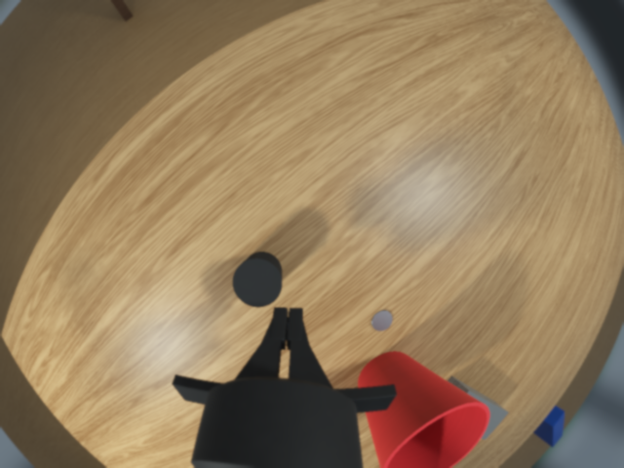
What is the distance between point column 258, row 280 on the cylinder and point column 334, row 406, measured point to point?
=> 0.104 m
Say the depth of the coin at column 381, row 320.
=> 0.214 m
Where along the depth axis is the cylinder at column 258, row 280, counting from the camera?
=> 0.158 m
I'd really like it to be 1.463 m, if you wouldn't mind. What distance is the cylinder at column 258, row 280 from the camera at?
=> 0.158 m
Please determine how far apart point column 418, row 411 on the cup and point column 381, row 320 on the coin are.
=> 0.1 m
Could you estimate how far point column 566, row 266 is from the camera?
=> 0.259 m
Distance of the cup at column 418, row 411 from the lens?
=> 0.12 m
